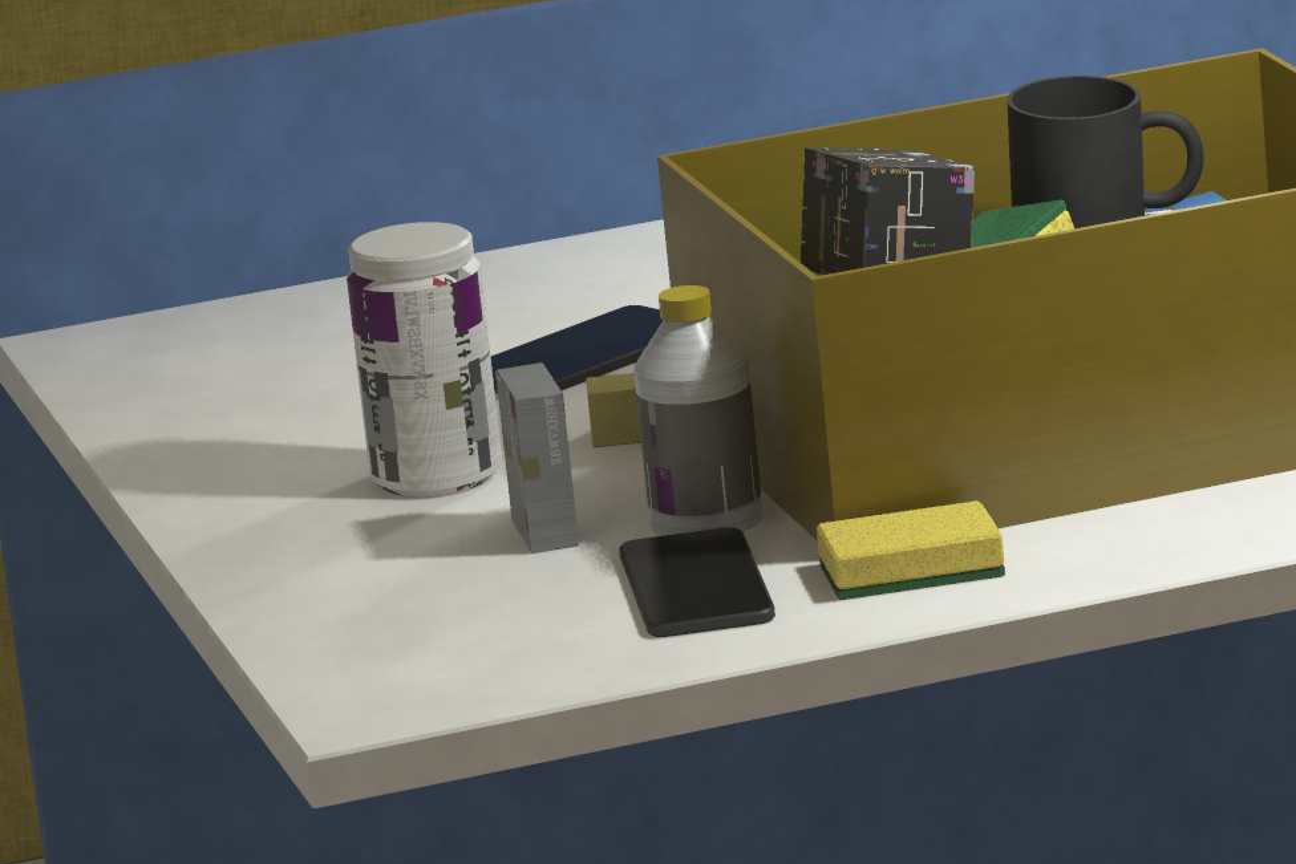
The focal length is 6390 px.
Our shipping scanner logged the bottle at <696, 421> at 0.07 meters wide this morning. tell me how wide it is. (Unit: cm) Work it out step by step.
Physical size = 7.0 cm (given)
So the width is 7.0 cm.
